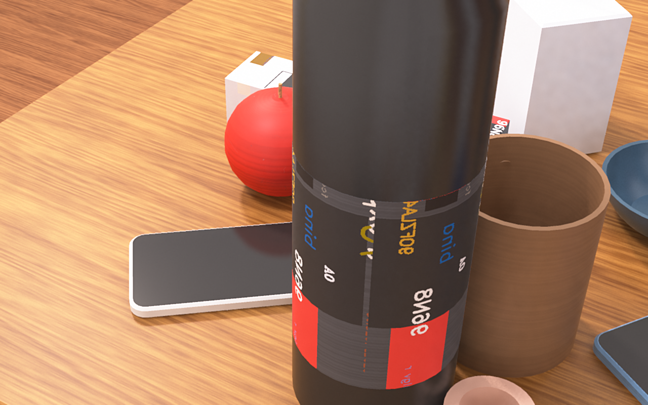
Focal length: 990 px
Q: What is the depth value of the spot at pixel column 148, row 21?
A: That's 99.1 in.
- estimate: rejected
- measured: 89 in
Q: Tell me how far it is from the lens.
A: The depth is 89 in.
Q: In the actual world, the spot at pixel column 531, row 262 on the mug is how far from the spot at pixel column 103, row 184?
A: I get 11.2 in.
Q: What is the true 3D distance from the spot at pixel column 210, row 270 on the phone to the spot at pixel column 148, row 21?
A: 71.4 in
